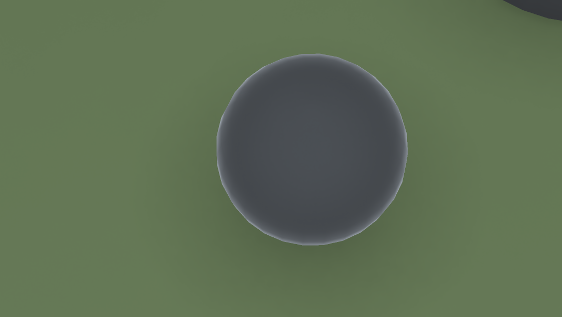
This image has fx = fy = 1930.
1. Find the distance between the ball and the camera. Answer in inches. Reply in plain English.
Measured from the camera, the ball is 25.2 in away.
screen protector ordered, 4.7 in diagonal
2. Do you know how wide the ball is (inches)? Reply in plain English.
For the ball, the width is 2.6 in.
